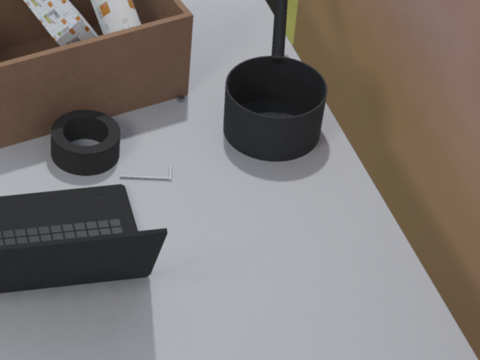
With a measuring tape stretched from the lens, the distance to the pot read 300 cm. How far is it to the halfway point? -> 150 cm
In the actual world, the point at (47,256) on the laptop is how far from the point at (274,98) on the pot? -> roughly 66 cm
